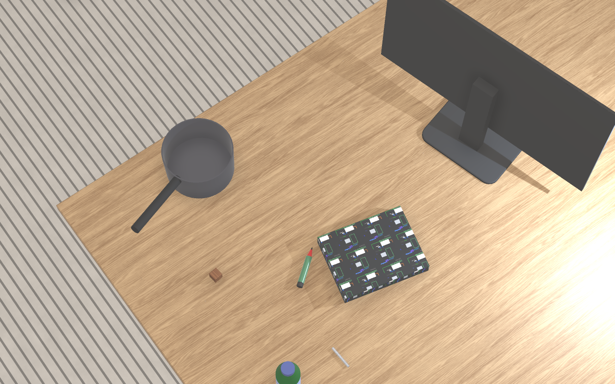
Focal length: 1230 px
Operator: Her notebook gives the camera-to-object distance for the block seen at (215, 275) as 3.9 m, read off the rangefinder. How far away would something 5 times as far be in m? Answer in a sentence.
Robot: That comes to 19.5 m.
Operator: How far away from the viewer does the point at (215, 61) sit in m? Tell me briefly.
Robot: Depth: 5.53 m.
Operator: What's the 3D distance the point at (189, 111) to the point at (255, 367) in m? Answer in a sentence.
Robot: It comes to 1.88 m.
